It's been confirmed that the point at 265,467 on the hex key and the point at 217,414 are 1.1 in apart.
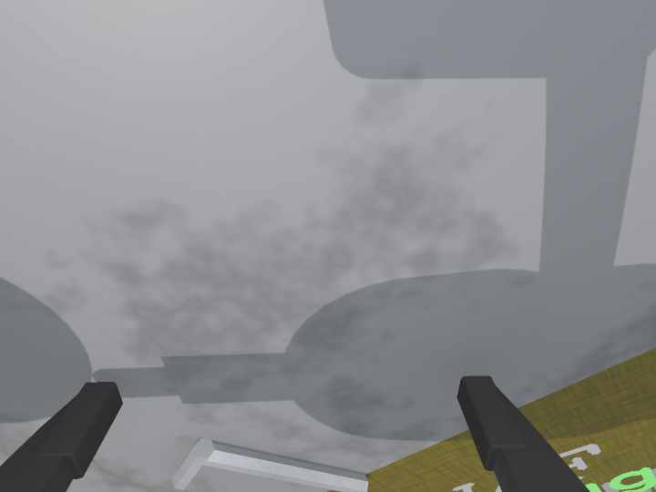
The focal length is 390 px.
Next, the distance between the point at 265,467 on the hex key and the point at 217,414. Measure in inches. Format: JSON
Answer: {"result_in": 1.1}
